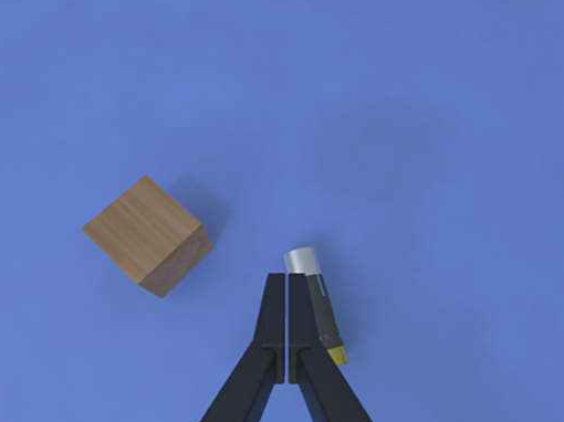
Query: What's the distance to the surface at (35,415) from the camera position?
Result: 14.7 cm
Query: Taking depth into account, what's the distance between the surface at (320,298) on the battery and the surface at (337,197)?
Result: 5.6 cm
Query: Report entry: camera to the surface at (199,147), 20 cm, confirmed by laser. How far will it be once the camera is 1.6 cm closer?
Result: 18.4 cm
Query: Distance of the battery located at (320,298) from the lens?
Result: 15.7 cm
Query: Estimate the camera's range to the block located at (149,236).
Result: 14.7 cm
